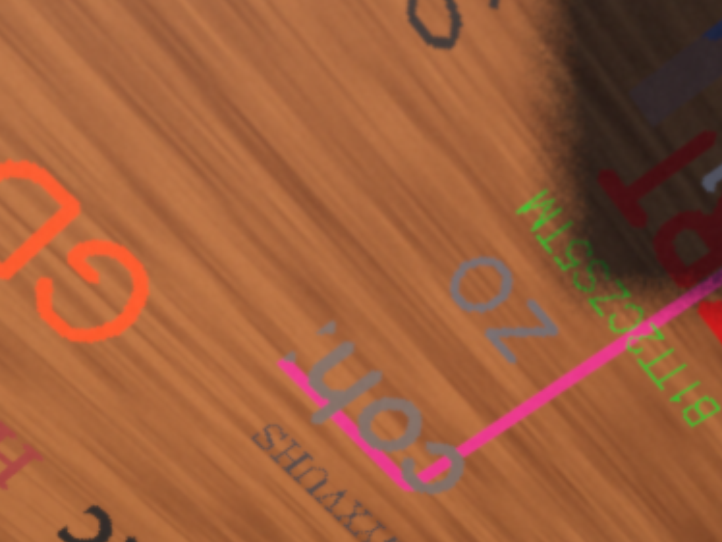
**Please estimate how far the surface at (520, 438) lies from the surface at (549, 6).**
55 mm.

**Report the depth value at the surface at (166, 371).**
115 mm.

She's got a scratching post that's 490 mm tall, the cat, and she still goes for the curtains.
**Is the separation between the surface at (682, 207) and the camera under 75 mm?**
No.

